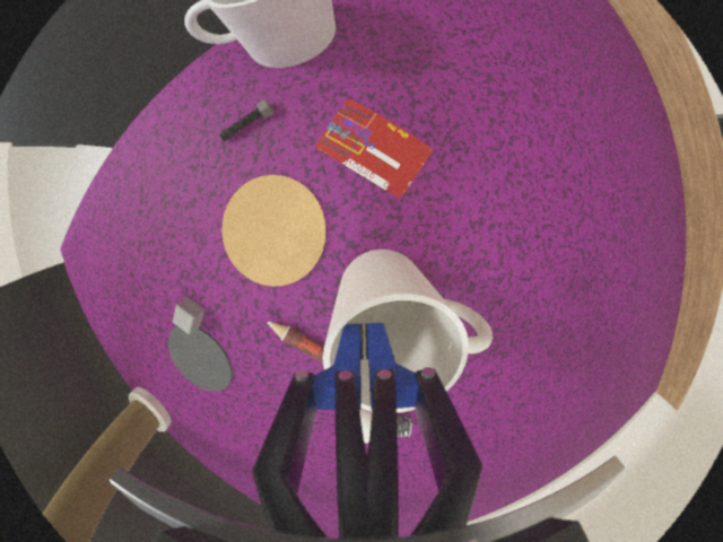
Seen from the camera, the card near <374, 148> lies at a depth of 191 millimetres.
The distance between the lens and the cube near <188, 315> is 205 millimetres.
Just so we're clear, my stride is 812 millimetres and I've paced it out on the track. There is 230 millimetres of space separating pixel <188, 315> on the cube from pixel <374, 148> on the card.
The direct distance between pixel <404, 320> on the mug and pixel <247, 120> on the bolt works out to 222 millimetres.
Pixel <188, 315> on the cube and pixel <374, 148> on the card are 230 millimetres apart.
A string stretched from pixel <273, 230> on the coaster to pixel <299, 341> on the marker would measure 101 millimetres.
